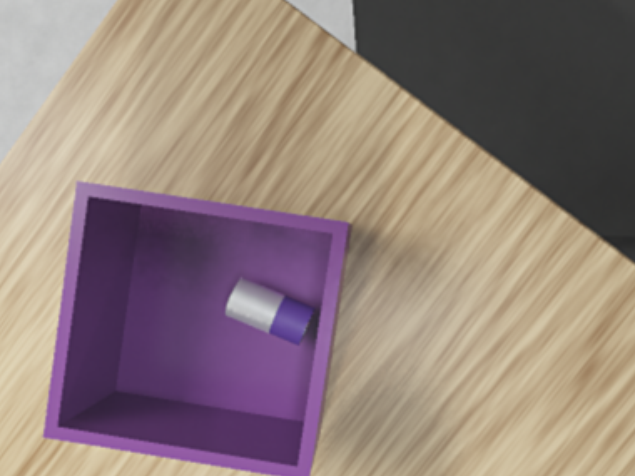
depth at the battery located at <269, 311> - 31.1 centimetres
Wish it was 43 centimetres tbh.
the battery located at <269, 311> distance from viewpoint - 31.1 centimetres
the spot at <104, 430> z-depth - 28.7 centimetres
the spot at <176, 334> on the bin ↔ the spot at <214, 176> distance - 10.9 centimetres
